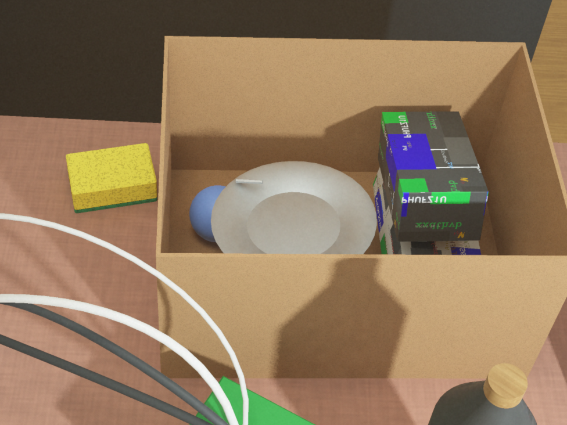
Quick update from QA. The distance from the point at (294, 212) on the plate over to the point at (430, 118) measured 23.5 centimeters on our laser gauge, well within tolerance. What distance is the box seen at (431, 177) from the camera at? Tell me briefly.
137.2 centimeters.
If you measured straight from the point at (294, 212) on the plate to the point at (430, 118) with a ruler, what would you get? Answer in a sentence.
It's 23.5 centimeters, as stated.
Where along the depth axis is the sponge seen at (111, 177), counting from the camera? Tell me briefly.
Depth: 153.8 centimeters.
